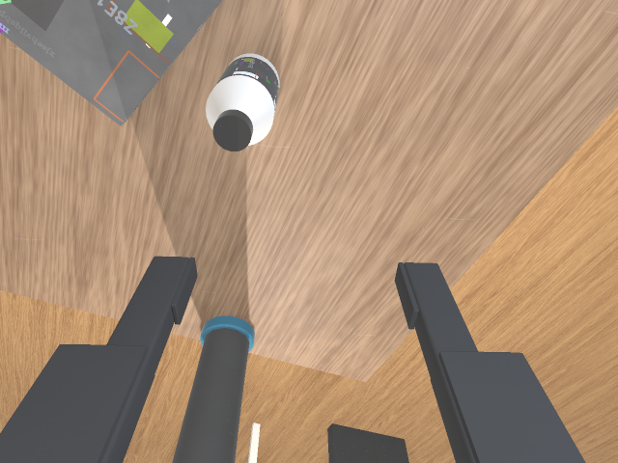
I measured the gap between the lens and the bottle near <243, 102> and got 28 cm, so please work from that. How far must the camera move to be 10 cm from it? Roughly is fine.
18 cm
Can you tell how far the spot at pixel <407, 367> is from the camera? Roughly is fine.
approximately 208 cm
